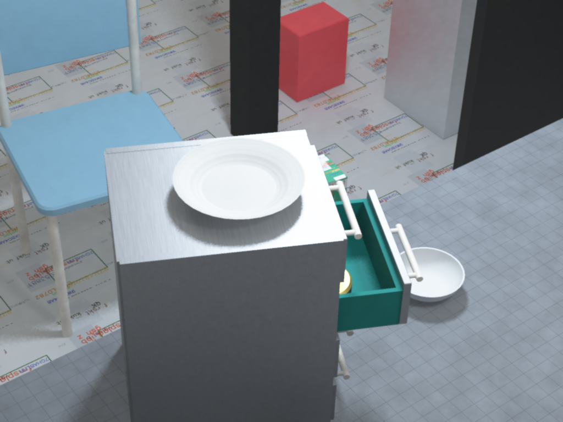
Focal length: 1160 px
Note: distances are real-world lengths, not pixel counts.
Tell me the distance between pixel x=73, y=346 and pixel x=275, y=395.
1.5 m

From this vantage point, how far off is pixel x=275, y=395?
1.78 m

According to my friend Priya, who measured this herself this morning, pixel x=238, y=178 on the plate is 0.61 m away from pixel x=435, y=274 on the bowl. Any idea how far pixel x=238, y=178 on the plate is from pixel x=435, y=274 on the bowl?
0.61 m

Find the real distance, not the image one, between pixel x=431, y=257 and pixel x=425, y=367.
0.26 m

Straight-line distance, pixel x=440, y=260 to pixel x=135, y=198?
0.73 m

